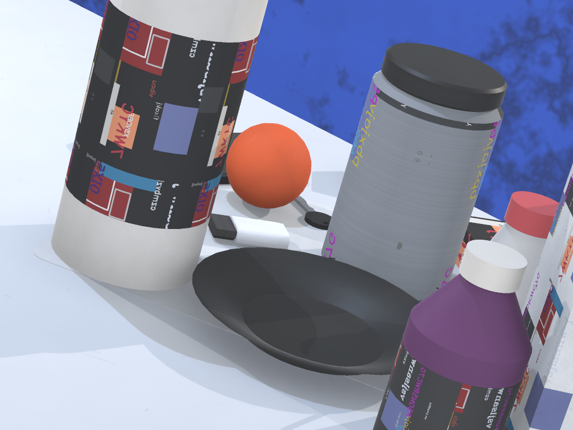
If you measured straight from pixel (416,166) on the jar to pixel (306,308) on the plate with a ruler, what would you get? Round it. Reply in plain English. 11 cm or so.
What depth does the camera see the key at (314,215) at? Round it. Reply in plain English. Around 122 cm.
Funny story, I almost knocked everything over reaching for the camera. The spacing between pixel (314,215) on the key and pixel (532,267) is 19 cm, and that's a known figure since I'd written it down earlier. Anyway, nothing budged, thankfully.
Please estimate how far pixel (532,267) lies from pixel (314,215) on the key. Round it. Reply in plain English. Straight line: 19 cm.
